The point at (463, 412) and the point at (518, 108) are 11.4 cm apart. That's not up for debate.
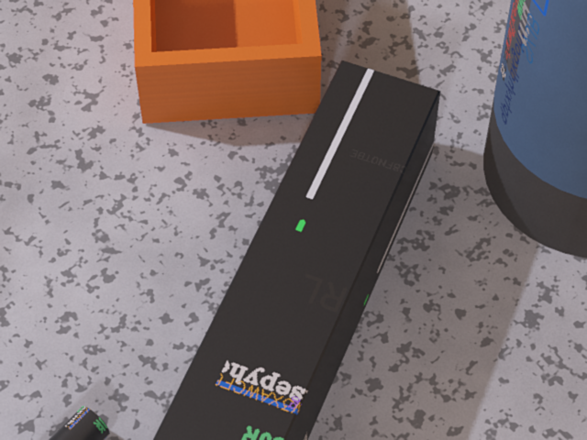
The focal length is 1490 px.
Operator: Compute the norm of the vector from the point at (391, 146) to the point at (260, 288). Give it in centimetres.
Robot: Straight line: 7.9 cm.
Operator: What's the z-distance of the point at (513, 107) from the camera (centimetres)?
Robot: The camera is 55 cm from the point at (513, 107).
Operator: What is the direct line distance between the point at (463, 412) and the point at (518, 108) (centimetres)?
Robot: It comes to 11.4 cm.
